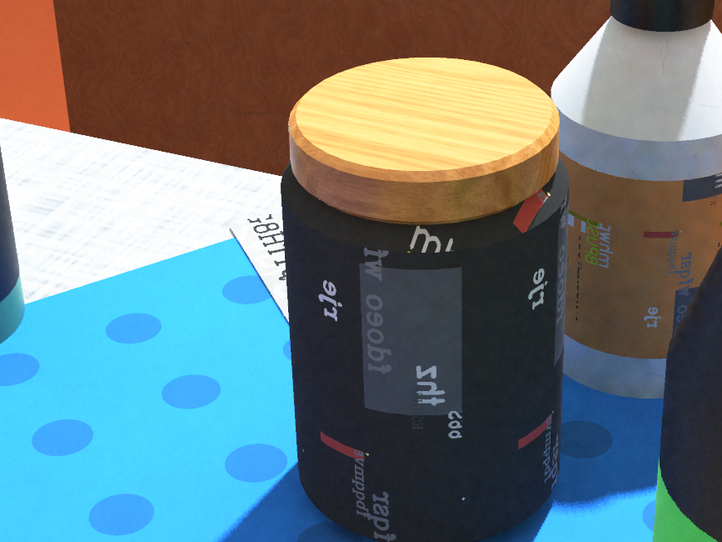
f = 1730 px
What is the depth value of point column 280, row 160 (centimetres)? Approximately 86.3 cm
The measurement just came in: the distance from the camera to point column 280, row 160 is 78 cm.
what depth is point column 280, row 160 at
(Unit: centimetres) 78 cm
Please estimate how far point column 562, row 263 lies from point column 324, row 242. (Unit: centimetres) Approximately 5.9 cm
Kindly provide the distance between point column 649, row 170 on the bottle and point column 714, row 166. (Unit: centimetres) Approximately 1.7 cm
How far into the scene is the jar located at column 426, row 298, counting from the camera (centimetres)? Approximately 39.1 cm
